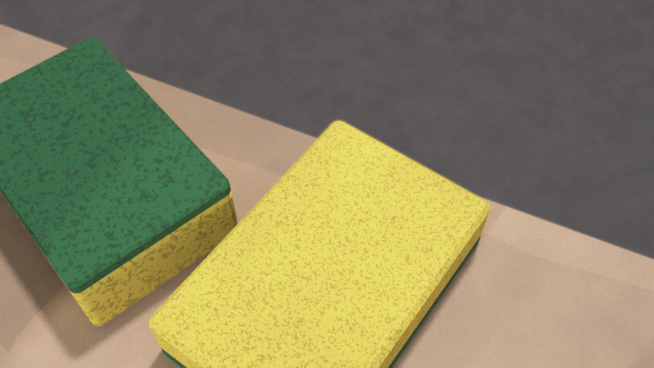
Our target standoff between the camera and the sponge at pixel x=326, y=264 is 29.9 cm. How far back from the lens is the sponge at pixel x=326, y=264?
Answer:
23.8 cm
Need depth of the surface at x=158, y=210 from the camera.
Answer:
24.2 cm
